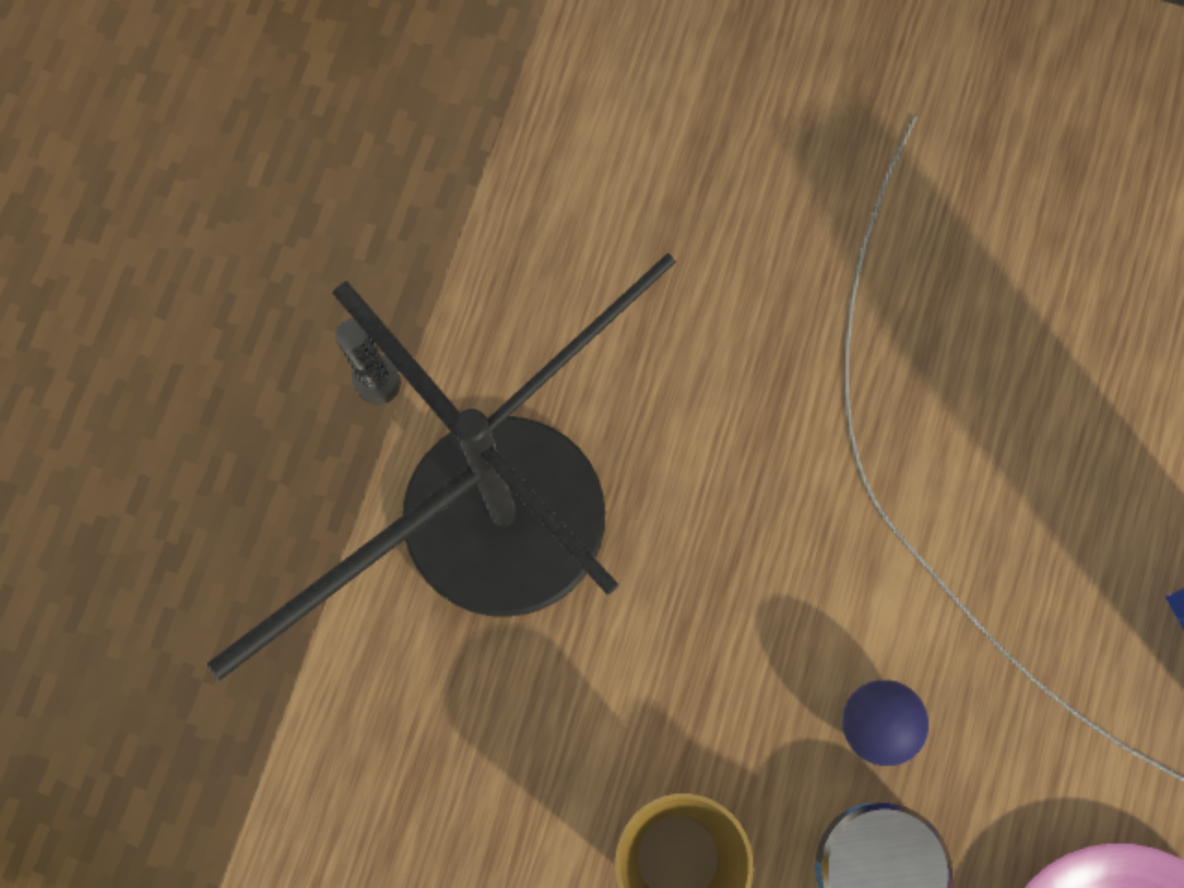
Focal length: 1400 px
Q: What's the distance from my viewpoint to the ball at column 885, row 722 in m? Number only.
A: 0.9
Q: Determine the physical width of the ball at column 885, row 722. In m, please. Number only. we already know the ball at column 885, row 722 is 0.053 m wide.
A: 0.053
